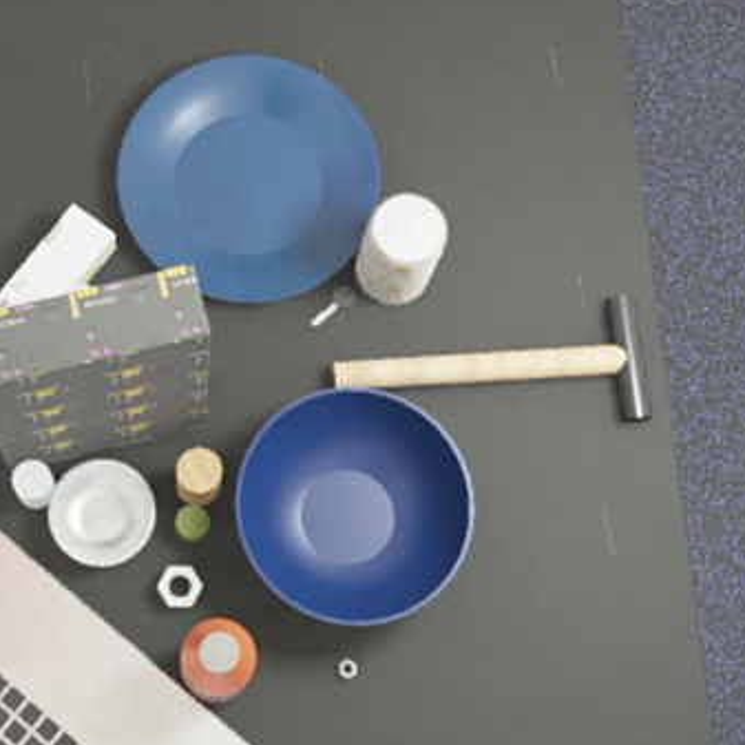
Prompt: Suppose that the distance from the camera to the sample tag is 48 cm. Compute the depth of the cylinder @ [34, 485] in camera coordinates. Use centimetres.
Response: 146 cm

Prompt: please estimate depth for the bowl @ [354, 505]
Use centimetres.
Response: 150 cm

